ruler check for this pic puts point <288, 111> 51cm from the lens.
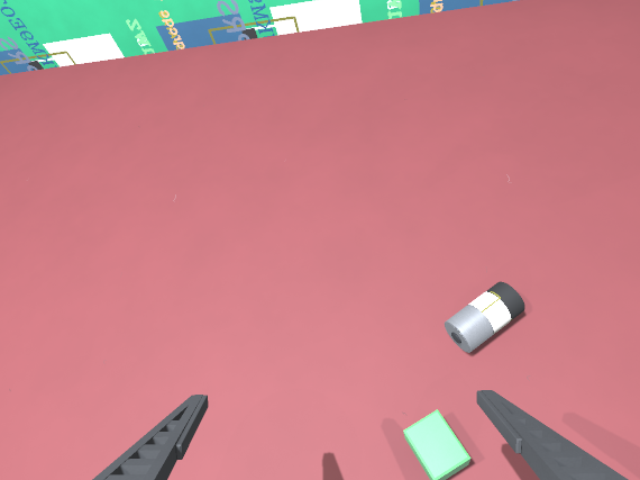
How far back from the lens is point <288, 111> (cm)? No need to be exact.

51cm

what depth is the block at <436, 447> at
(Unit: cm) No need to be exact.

26cm

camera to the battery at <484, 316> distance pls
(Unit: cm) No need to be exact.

30cm

